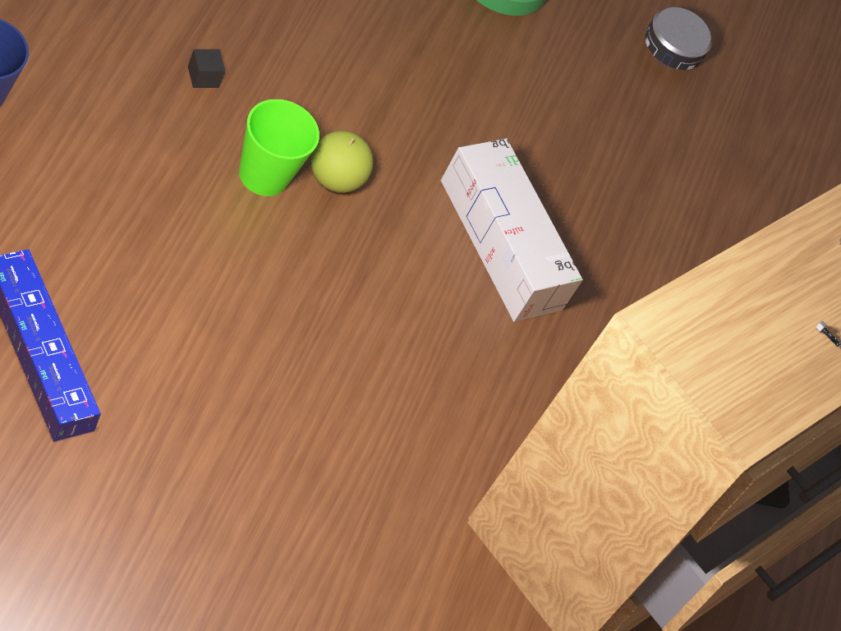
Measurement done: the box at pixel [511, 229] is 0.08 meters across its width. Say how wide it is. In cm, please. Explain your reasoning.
Physical size = 8.0 cm (from the question)
There's nothing to calculate: the width is 8.0 cm.
